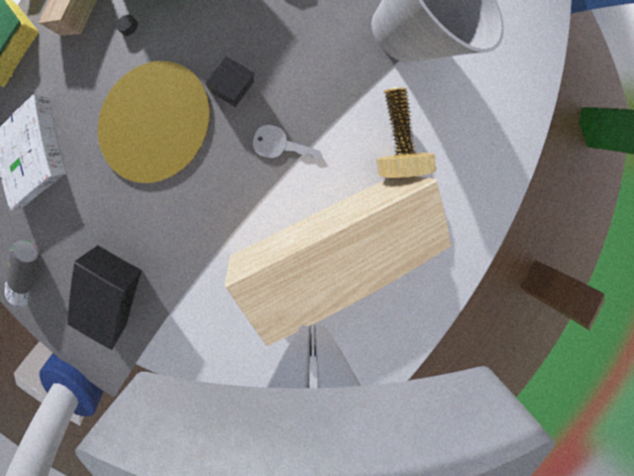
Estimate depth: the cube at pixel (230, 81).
Approx. 6 in.
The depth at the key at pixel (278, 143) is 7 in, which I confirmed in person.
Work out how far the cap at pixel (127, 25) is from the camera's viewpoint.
Approx. 4.5 in.
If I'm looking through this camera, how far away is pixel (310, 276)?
Approx. 6.3 in.
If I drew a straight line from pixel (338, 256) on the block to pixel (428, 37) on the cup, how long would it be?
Approx. 6 in.
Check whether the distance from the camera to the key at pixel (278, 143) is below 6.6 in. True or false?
False.
